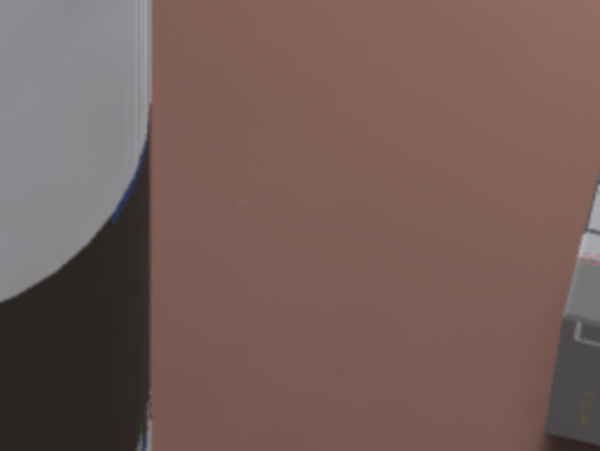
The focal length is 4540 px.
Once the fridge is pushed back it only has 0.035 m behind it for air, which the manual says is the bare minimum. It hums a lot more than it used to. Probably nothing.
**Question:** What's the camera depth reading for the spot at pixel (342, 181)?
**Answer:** 0.946 m

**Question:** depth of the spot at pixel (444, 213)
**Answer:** 0.942 m

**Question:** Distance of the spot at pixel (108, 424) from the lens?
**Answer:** 0.824 m

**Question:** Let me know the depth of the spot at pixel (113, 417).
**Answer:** 0.824 m

